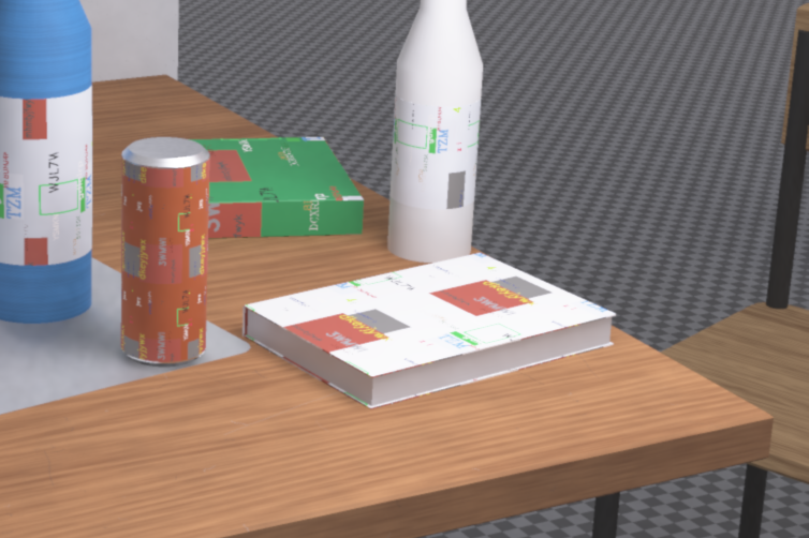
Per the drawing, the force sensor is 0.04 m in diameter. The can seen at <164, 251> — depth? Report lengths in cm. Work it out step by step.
Real span ≈ 5.2 cm
Opposite edges: (121, 251), (207, 251)
Span in the image = 207 - 121 = 86 px
Focal length ≈ 2040 px
Depth = focal length · real span / span in the image = 2040 · 5.2 / 86 = 123.3 cm
